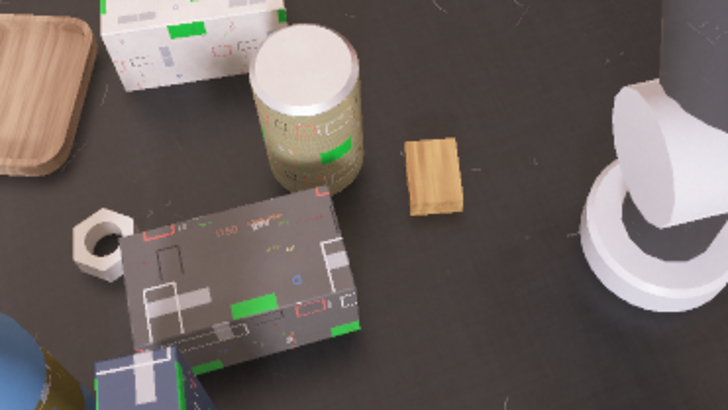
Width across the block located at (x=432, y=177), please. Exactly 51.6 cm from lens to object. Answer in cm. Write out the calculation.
Distance from the camera ≈ 51.6 cm, as given
Edges: (406, 179), (457, 174)
Size in pixels = sqrt((457 - 406)^2 + (179 - 174)^2) = 51 px
Focal length ≈ 970 px
Real size = distance from the camera * size in pixels / focal length = 51.6 * 51 / 970 = 2.7 cm
